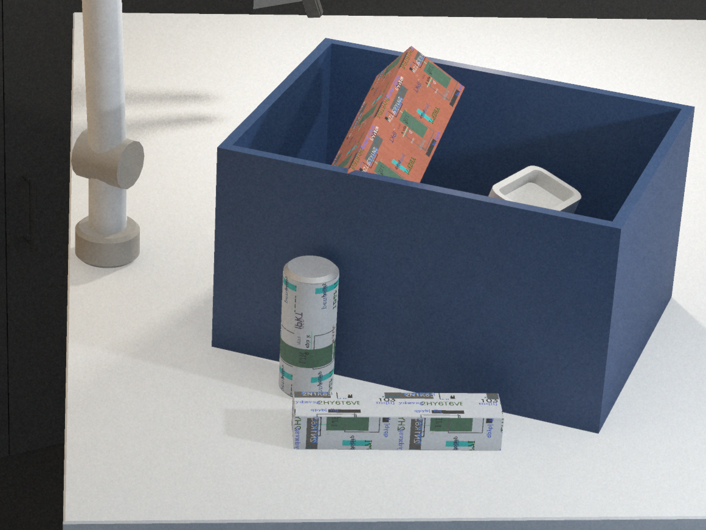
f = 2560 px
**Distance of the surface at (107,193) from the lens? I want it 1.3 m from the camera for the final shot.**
Approx. 2.66 m.

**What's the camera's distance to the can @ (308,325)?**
Approx. 2.43 m.

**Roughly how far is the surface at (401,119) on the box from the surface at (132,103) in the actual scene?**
Approx. 0.66 m.

